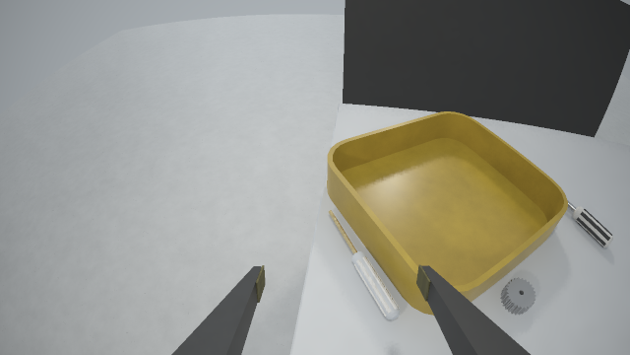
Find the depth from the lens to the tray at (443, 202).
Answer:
14.8 inches
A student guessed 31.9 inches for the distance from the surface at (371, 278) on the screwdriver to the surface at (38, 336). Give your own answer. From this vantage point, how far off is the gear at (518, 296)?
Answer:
10.2 inches
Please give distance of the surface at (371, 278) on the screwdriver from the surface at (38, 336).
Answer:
59 inches
